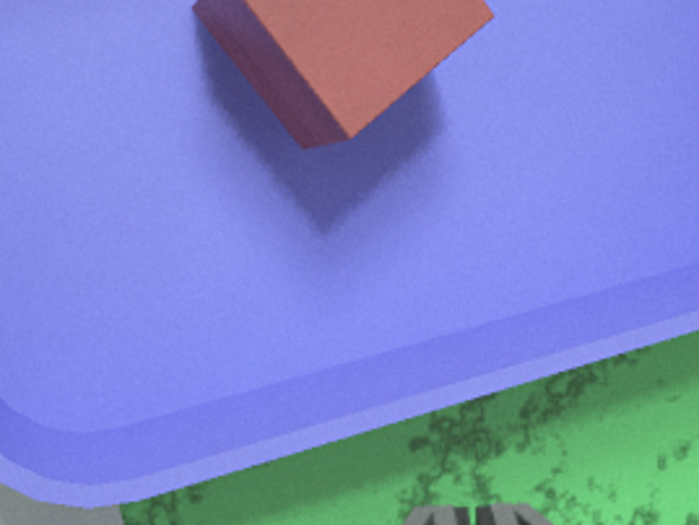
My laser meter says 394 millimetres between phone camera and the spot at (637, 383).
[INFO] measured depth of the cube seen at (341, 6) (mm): 290
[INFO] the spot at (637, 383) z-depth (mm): 394
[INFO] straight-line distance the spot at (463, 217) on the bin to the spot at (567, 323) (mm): 55
